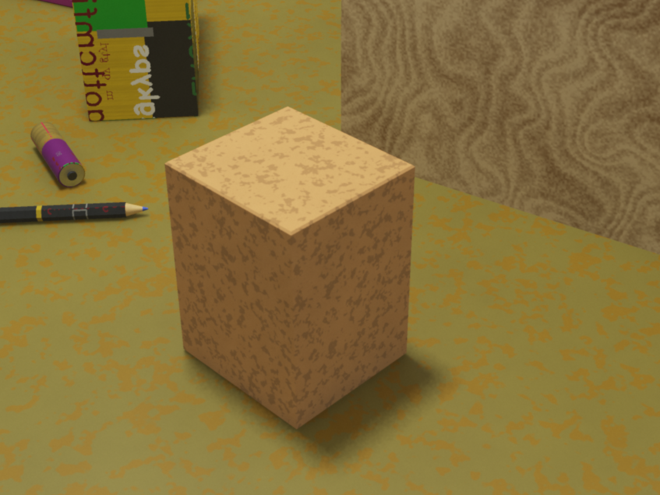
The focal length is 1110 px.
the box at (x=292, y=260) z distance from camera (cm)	38
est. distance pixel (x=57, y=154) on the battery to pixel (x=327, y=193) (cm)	23
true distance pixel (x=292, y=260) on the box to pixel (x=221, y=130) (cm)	25
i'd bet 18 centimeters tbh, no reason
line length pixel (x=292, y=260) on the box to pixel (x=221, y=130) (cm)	25
